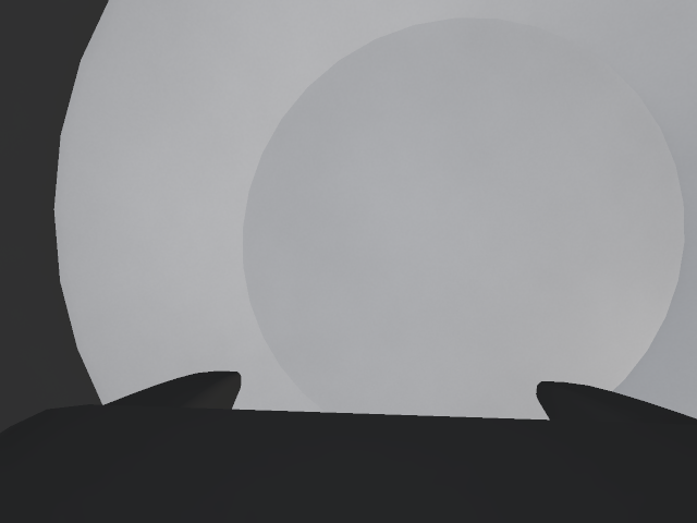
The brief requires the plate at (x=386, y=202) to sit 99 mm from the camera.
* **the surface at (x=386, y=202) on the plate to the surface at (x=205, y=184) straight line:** 57 mm
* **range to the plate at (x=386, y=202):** 116 mm
